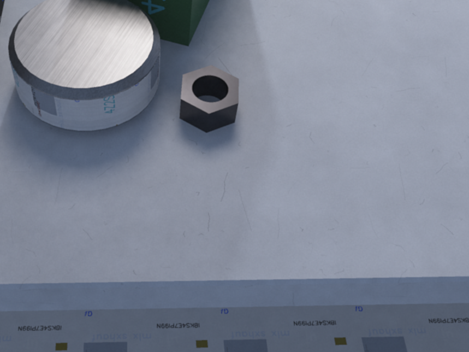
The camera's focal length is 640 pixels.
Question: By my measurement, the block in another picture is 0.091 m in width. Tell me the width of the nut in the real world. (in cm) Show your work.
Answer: Depth ~ 35.8 cm
Edges: (180, 96), (238, 101)
Apparent size = sqrt((238 - 180)**2 + (101 - 96)**2) = 58 px
Real size = depth * apparent size / focal length = 35.8 * 58 / 640 = 3.2 cm
